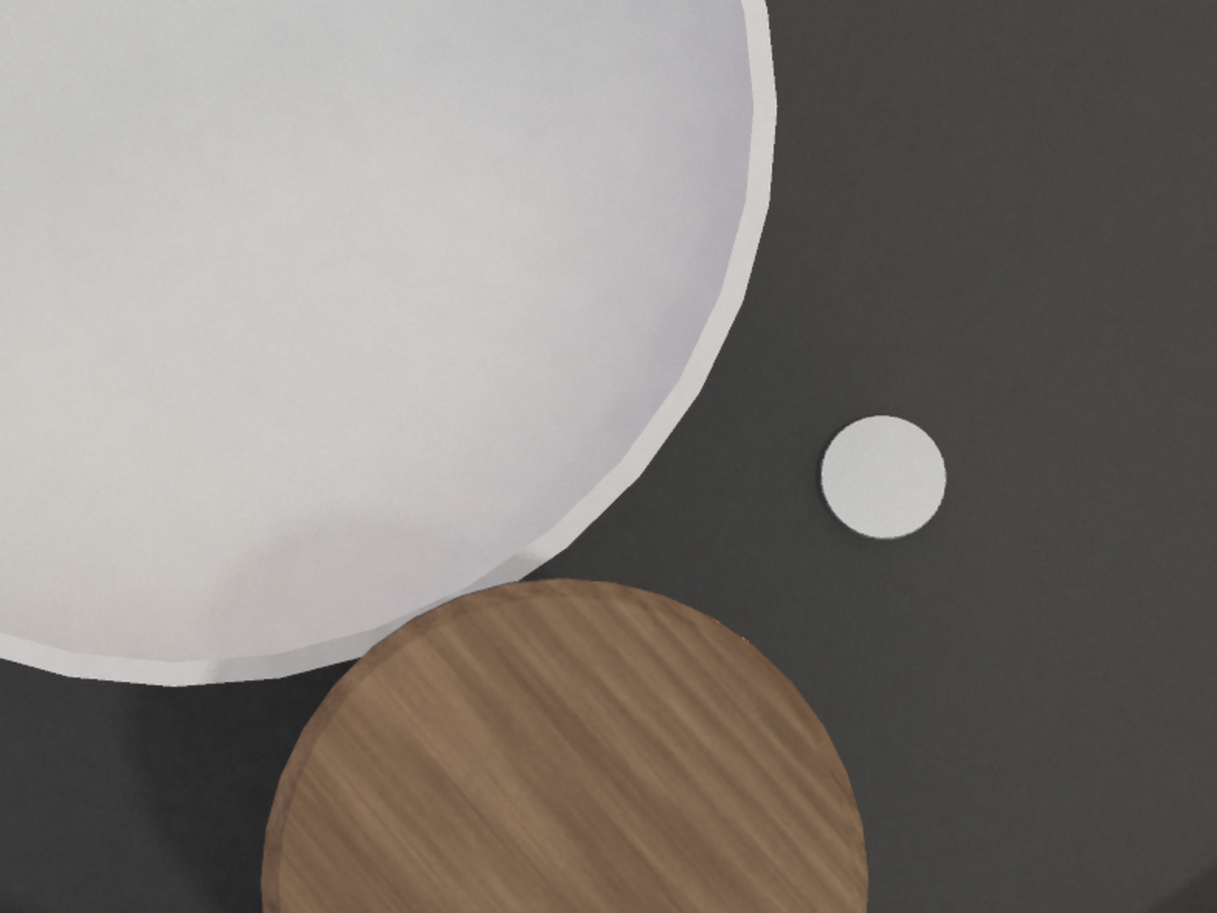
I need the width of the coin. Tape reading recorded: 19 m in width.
It looks closer to 19 mm, so I'd double-check that 19 m.
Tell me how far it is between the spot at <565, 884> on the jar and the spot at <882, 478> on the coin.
122 mm
